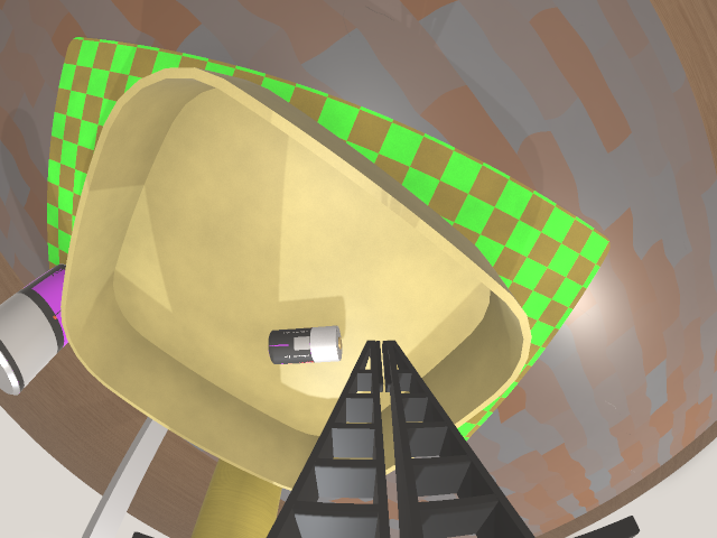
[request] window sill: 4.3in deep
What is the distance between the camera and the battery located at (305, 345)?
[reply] 9.1in
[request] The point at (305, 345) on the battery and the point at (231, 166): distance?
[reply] 5.2in
